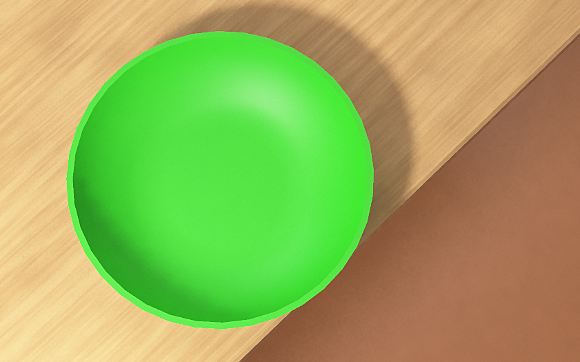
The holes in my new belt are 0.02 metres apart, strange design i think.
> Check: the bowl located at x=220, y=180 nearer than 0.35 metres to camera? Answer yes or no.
no
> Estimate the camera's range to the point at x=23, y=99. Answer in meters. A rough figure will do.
0.46 metres
